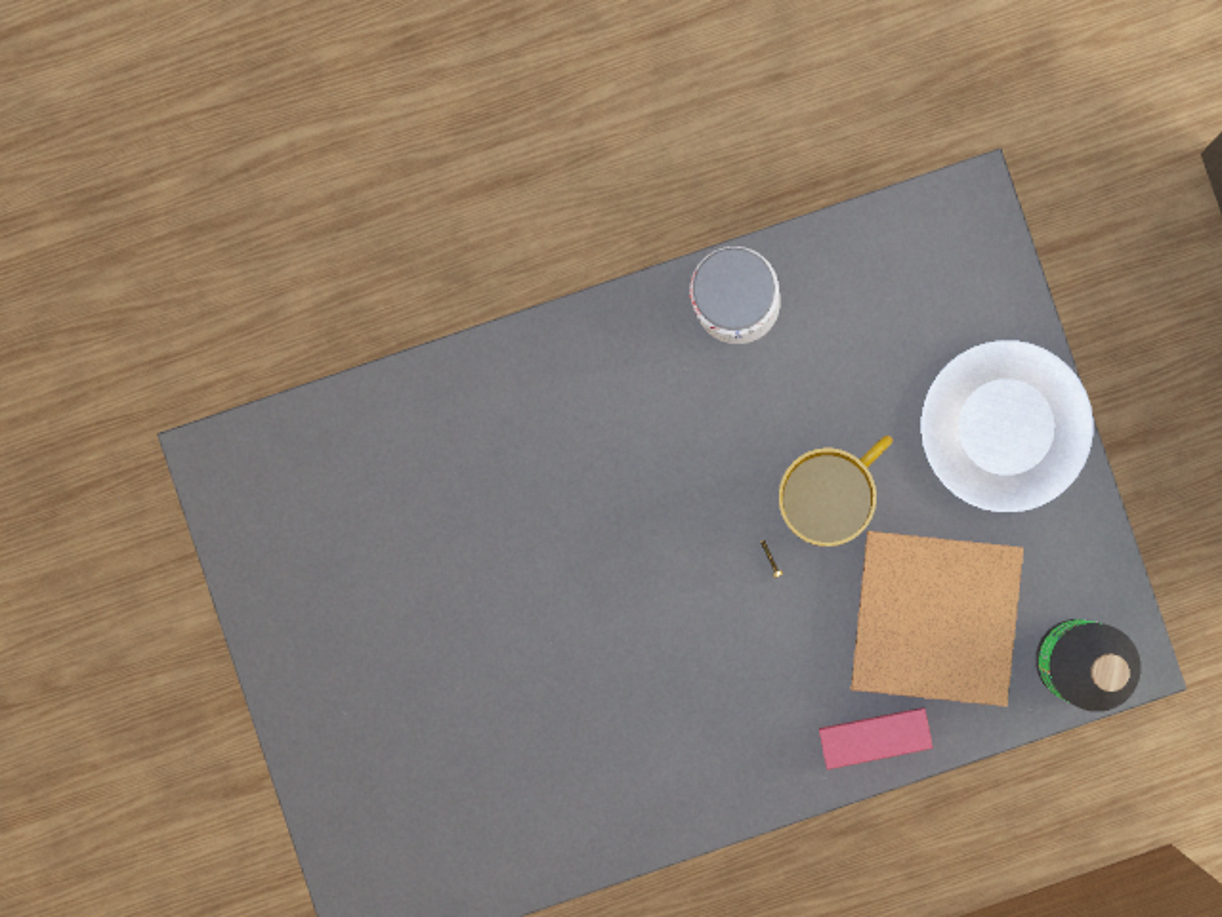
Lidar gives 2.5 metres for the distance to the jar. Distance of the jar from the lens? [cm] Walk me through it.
Distance = 250.0 cm (given)
No estimate is needed, so the answer is 250.0 cm.
